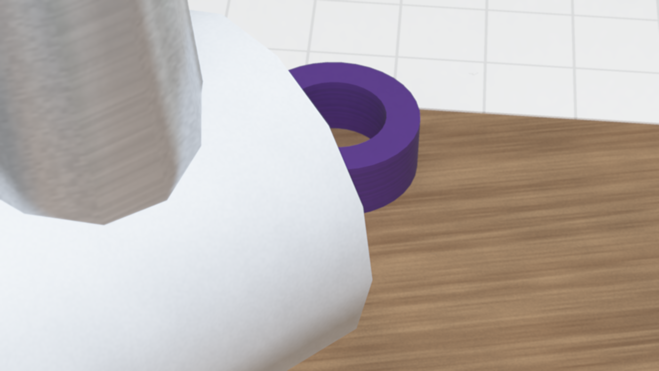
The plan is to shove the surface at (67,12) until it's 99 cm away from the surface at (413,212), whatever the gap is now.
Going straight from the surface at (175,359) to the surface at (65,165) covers 4 cm.
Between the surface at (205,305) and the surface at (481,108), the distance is 30 cm.
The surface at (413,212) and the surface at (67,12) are 29 cm apart.
